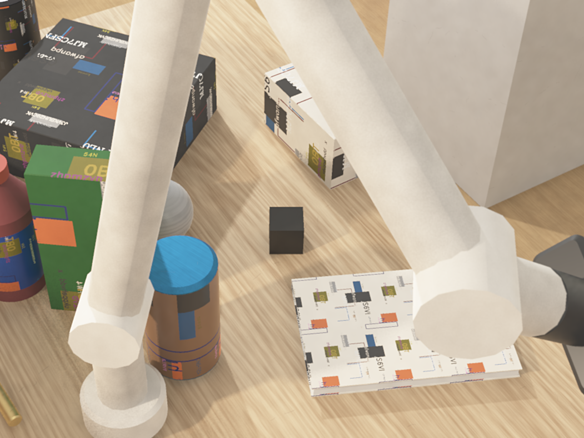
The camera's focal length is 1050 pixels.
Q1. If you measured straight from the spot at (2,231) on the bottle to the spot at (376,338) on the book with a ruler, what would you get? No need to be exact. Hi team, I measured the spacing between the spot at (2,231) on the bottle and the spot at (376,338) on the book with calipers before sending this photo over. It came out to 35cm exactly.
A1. 35cm.

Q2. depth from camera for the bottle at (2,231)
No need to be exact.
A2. 93cm.

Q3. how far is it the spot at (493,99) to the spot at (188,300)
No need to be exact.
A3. 153cm.

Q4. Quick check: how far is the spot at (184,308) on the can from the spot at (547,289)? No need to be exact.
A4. 37cm.

